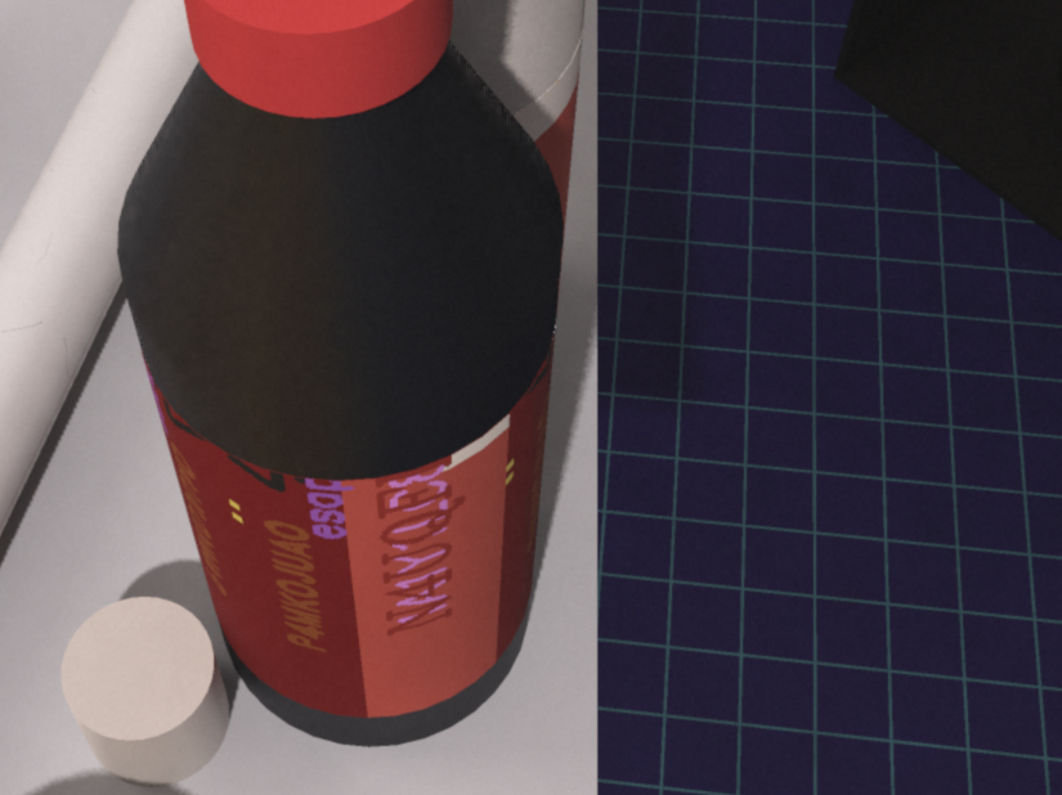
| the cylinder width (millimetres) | 26 |
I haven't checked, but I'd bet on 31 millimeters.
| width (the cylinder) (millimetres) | 26 |
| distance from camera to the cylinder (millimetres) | 289 |
